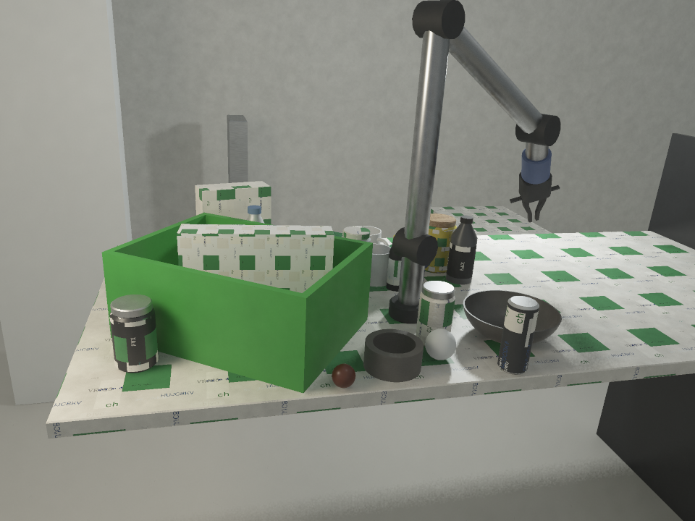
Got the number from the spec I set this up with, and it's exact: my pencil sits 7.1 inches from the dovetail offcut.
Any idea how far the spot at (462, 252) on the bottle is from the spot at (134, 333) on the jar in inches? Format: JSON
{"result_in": 30.5}

